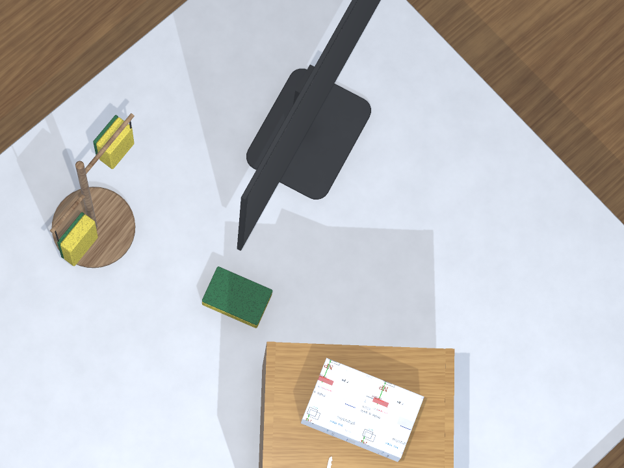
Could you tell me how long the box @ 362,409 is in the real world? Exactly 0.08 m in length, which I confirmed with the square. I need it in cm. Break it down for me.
True span = 8.0 cm (as stated)
Answer: 8.0 cm
